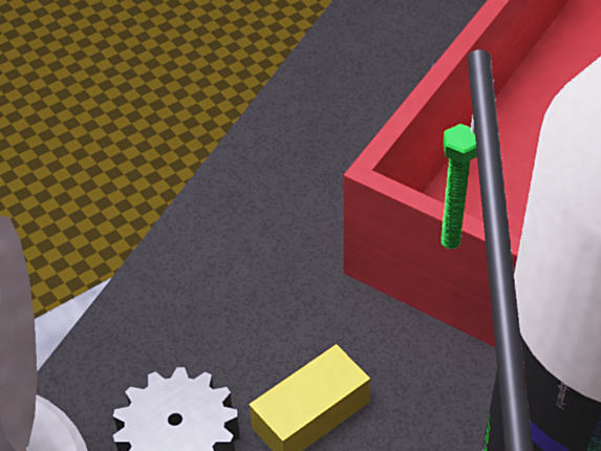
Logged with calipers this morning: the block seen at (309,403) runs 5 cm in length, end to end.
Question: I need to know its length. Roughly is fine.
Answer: 5 cm.

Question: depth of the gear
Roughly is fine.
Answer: Approximately 51 cm.

